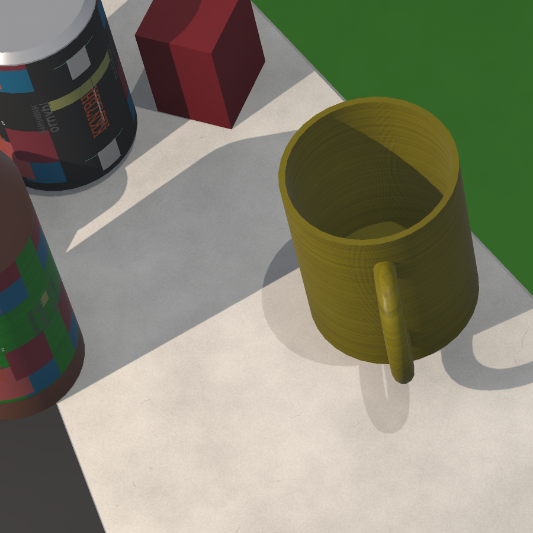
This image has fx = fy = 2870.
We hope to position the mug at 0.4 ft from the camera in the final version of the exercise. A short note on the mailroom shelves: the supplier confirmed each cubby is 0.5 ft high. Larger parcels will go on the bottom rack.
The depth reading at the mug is 4.4 ft.
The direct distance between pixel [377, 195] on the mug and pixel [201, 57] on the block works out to 0.4 ft.
